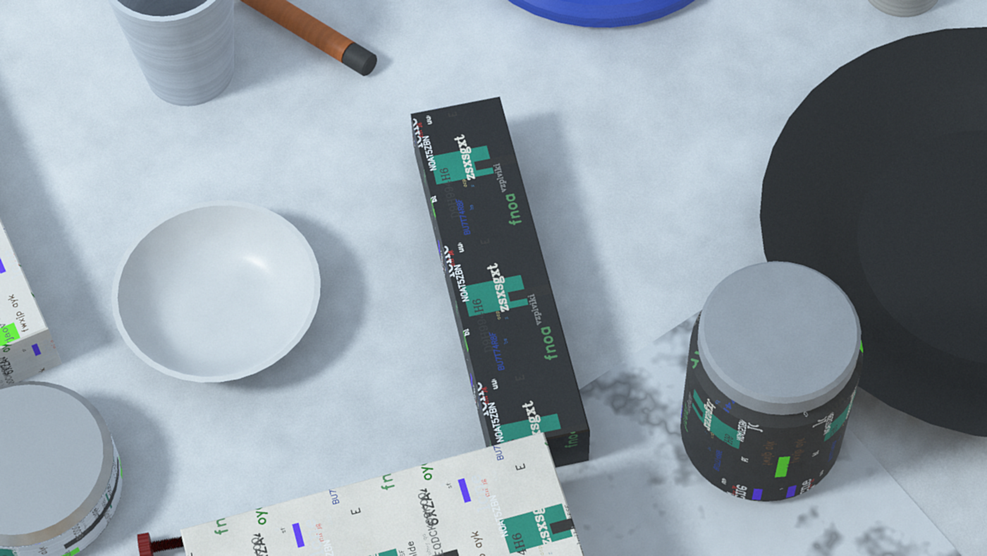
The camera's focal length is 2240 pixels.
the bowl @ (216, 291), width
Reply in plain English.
Width-wise, the bowl @ (216, 291) comes in at 10.2cm.
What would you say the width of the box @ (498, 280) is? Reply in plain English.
The span of the box @ (498, 280) from edge to edge is 4.9cm.
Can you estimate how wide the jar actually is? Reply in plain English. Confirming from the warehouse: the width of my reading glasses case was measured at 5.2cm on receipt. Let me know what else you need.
The true width of the jar is 7.5cm.
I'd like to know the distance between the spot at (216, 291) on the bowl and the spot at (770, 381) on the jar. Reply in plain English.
Taking depth into account, the spot at (216, 291) on the bowl and the spot at (770, 381) on the jar are 30cm apart.
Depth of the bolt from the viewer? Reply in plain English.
Relative to the camera, the bolt sits at a depth of 104.8cm.
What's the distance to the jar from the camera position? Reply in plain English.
The camera depth at the jar is 97.7cm.
